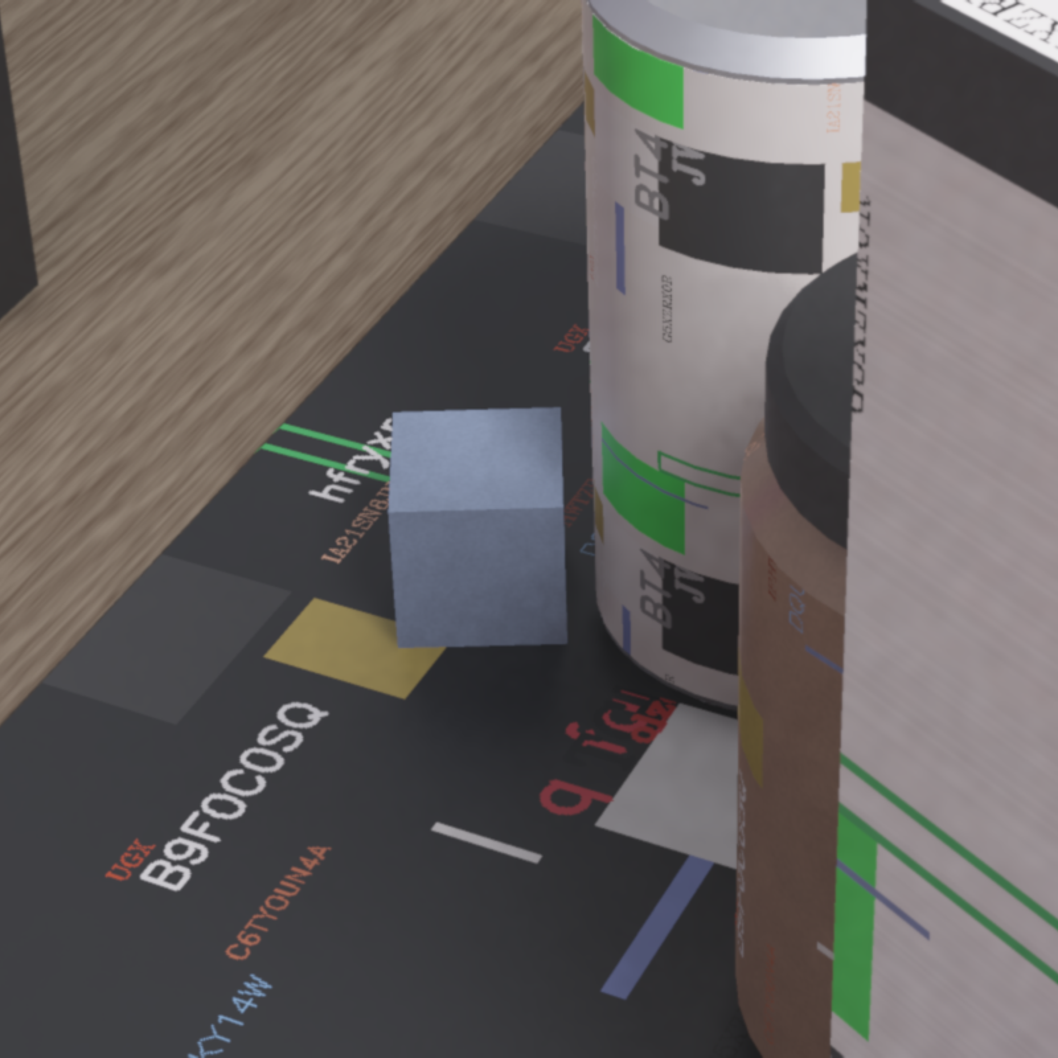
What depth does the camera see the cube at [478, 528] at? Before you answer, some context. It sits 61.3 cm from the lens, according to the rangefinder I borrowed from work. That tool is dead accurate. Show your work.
Depth = 61.3 cm, as given
There's nothing to calculate: the depth is 61.3 cm.
